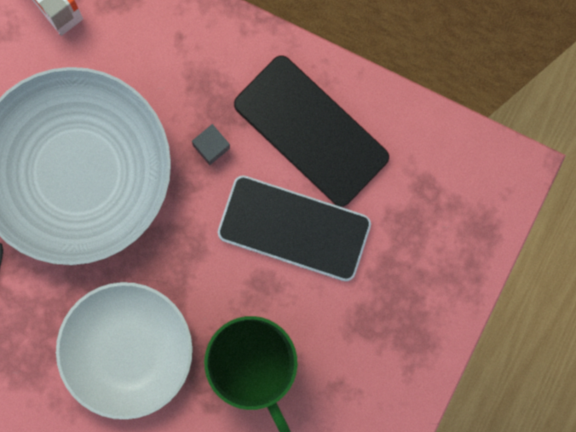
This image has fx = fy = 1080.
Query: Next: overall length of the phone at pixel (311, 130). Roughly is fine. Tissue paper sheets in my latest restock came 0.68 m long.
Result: 0.15 m
